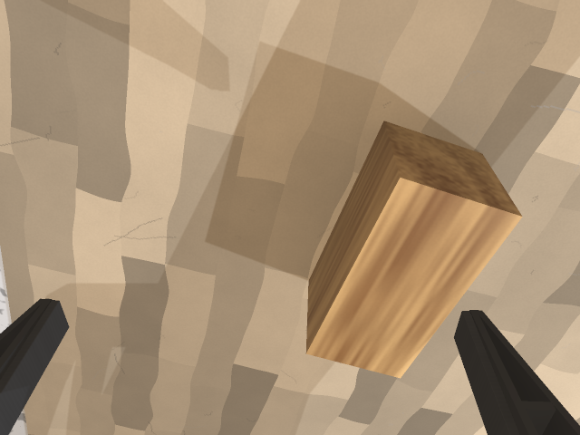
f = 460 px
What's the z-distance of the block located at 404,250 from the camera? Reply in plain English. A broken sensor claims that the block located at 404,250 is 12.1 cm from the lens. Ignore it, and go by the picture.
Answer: It's roughly 14.9 cm from the lens.
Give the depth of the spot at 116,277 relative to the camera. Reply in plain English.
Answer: Its depth is about 22.1 cm.
